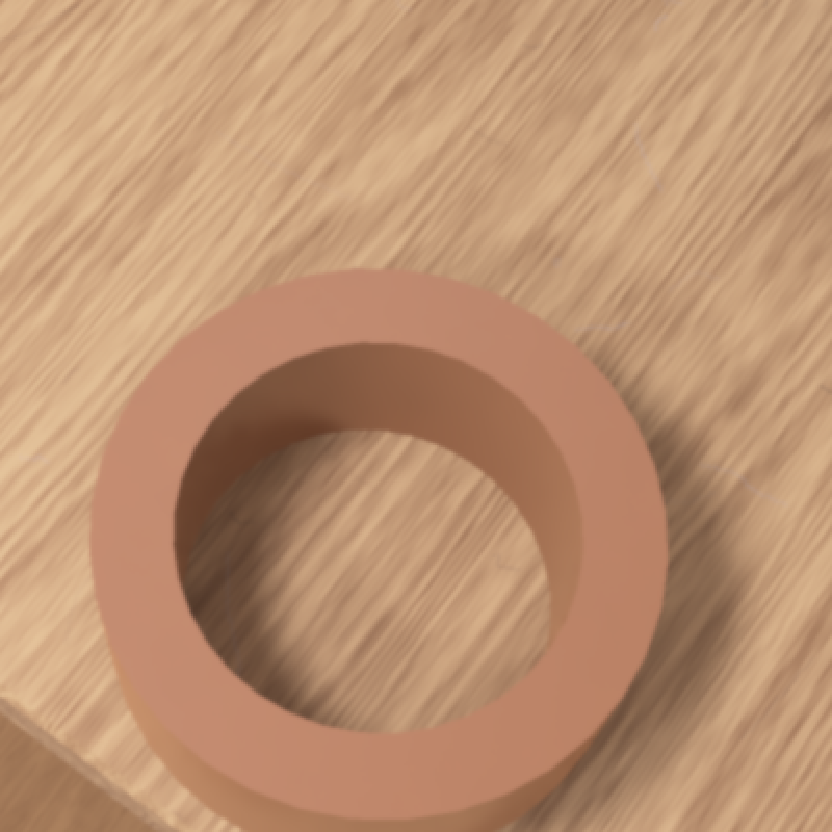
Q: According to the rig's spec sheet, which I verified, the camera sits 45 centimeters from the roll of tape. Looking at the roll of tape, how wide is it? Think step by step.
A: Depth ≈ 45.0 cm (your figure)
Endpoints: (129, 400), (607, 719)
Apparent size = √((607 - 129)² + (719 - 400)²) = 575 px
Focal length ≈ 2130 px
Actual size = depth × apparent size / focal length = 45.0 × 575 / 2130 = 12.1 cm
